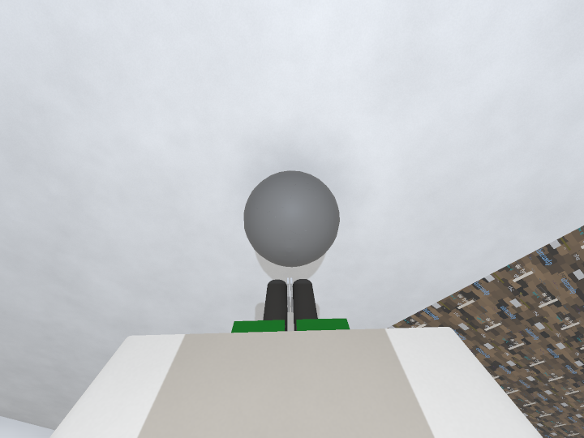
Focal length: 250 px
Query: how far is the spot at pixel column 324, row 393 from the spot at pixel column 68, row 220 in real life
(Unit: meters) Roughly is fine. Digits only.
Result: 0.27
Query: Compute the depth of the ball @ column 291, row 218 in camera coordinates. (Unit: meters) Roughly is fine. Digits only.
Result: 0.14
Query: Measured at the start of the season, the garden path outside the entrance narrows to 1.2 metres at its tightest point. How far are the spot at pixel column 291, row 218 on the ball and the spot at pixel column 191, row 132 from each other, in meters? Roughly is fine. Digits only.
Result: 0.1
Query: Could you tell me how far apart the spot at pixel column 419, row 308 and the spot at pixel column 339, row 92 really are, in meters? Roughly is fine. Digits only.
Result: 0.24
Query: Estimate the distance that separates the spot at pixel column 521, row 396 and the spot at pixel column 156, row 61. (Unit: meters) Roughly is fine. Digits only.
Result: 2.84
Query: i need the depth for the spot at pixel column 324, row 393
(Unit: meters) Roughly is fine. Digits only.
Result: 0.06
